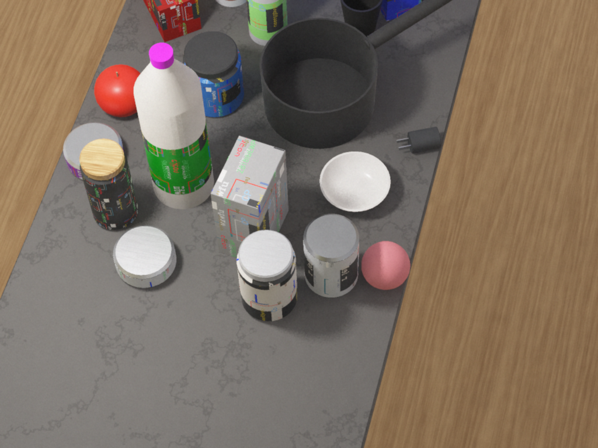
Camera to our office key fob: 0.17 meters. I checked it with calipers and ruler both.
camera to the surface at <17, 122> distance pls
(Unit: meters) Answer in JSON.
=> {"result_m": 3.22}
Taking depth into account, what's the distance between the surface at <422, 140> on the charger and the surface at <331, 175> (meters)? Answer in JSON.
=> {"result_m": 0.14}
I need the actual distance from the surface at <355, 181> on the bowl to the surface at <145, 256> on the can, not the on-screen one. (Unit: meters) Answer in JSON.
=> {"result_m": 0.32}
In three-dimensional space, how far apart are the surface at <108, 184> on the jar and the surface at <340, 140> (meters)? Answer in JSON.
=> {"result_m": 0.36}
